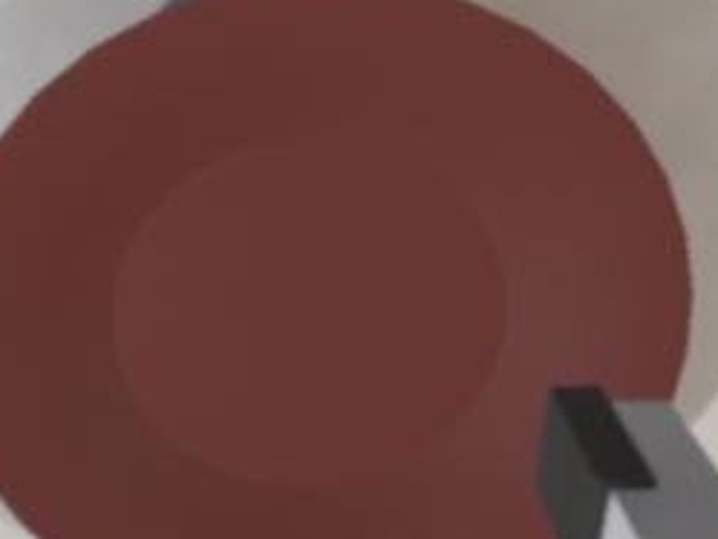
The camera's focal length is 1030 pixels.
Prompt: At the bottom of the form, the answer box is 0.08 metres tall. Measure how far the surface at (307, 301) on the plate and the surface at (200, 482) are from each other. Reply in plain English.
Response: Going straight from the surface at (307, 301) on the plate to the surface at (200, 482) covers 0.06 metres.

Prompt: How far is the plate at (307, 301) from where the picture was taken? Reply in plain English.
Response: The plate at (307, 301) is at a depth of 0.255 metres.

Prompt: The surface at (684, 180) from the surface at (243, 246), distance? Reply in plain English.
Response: The 3D distance between the surface at (684, 180) and the surface at (243, 246) comes to 0.105 metres.

